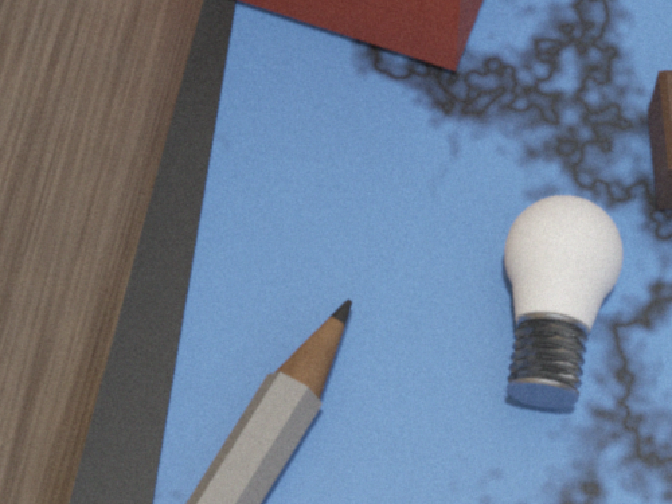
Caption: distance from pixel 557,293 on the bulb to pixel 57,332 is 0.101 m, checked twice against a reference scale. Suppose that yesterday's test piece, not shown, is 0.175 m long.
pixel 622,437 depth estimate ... 0.45 m
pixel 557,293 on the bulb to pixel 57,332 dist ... 0.101 m
